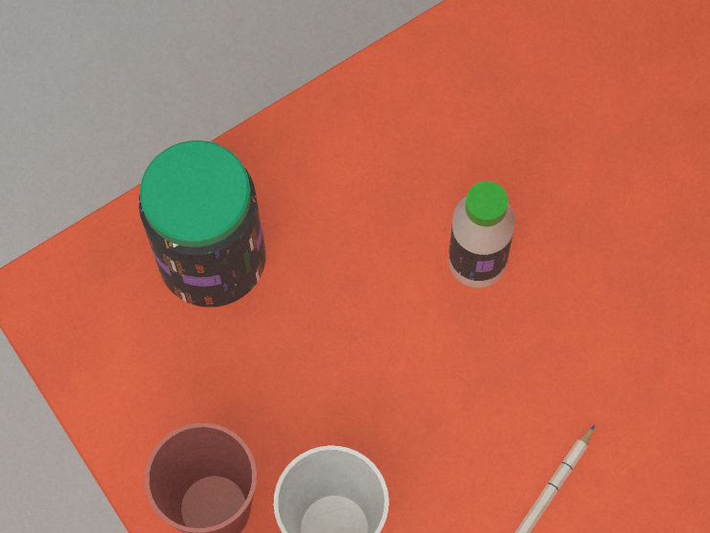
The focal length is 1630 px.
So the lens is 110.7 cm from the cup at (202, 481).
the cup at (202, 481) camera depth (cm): 110.7
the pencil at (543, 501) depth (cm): 109.5
